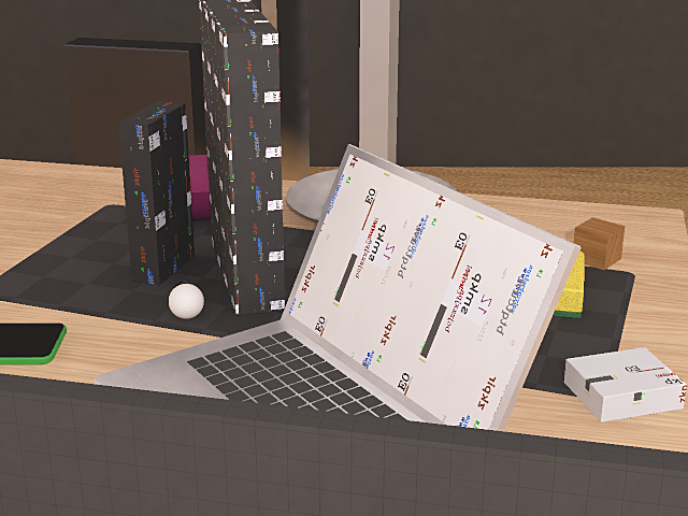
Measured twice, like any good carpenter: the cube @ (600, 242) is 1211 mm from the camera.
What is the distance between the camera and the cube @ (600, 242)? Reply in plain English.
No need to estimate: it's 1211 mm.
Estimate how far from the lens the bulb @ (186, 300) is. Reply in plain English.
The depth is 1089 mm.
